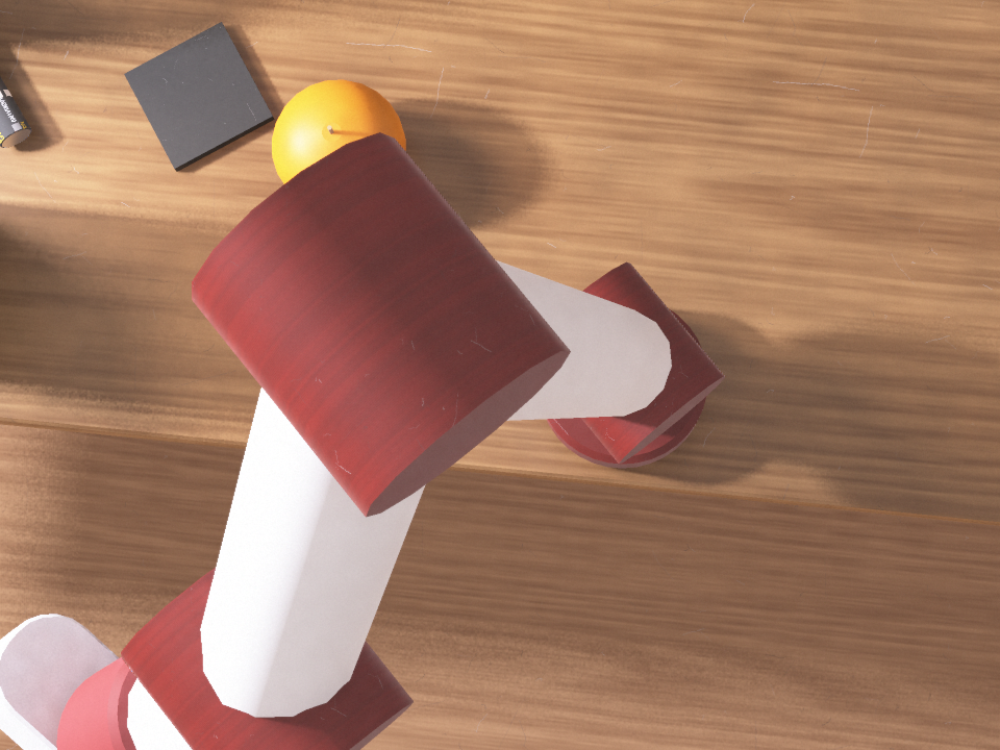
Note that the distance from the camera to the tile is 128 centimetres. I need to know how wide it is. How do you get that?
Depth ~ 128.0 cm (as stated)
Edges: (150, 122), (247, 71)
Size in pixels = sqrt((247 - 150)**2 + (122 - 71)**2) = 110 px
Focal length ~ 2140 px
True size = depth * size in pixels / focal length = 128.0 * 110 / 2140 = 6.6 cm
